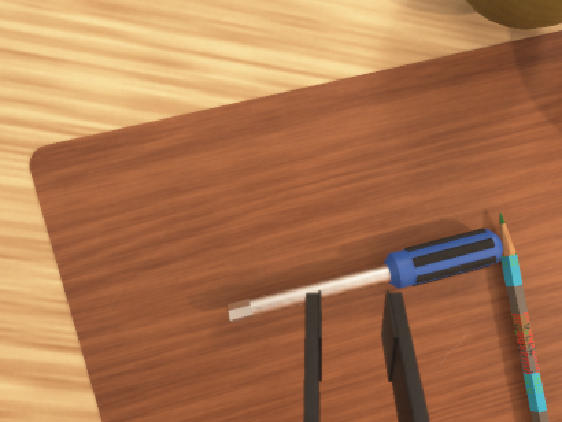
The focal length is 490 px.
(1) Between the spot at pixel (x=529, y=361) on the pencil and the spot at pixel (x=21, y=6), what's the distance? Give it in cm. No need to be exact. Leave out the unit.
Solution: 27
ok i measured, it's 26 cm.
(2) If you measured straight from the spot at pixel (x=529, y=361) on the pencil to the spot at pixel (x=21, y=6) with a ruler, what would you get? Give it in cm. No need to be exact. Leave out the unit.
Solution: 26
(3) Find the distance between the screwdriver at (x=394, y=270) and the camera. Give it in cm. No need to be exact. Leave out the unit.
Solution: 20
